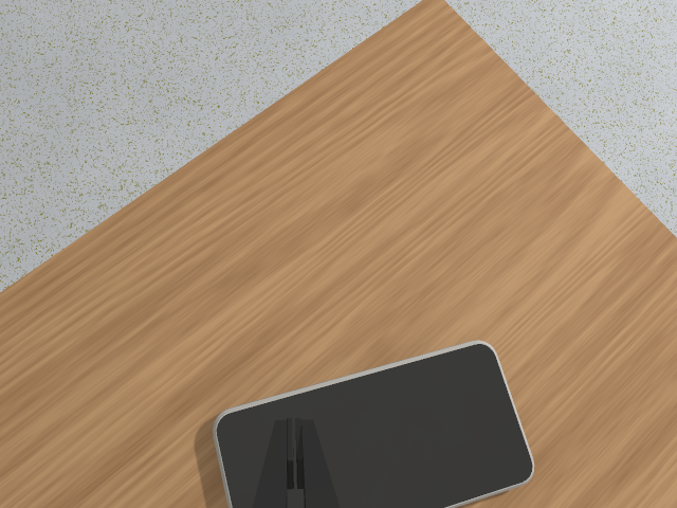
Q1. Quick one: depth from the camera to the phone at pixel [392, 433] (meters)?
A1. 0.246 m

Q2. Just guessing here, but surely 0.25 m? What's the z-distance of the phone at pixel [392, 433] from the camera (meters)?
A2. 0.246 m

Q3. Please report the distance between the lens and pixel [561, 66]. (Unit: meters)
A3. 0.328 m

